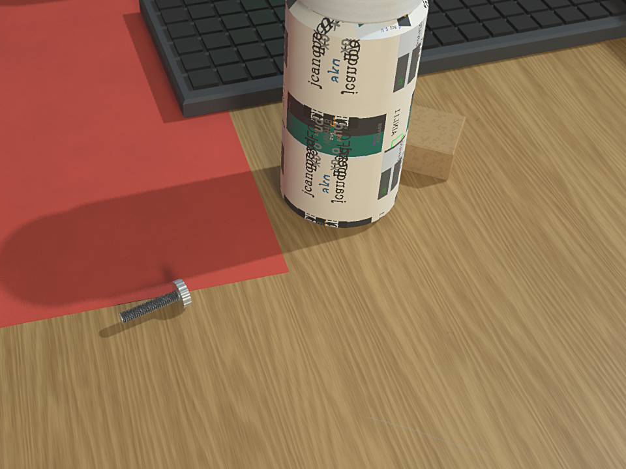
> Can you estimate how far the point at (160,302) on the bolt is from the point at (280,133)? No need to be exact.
6 in
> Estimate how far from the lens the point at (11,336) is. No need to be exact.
16 in
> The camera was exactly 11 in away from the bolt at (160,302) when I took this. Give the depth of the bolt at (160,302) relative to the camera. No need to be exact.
11 in
